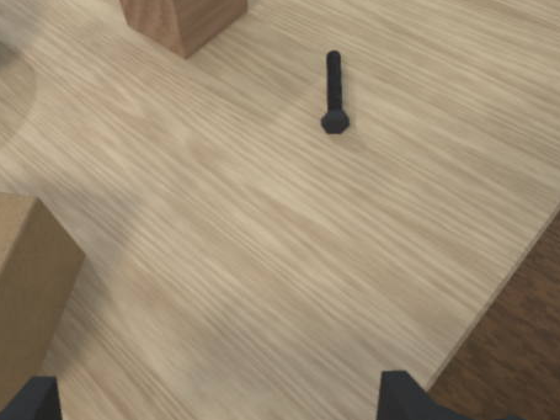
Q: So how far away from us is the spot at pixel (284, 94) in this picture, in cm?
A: 26.1 cm
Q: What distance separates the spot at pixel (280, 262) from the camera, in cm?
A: 20.5 cm
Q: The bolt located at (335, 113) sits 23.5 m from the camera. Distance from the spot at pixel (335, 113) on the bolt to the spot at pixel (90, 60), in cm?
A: 16 cm
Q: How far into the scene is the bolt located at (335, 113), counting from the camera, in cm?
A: Roughly 23.5 cm. The 23.5 m figure must have the wrong number or unit.
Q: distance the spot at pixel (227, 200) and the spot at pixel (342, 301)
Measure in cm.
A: 7.4 cm
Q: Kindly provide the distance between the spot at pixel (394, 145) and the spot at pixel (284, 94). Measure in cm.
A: 6.7 cm
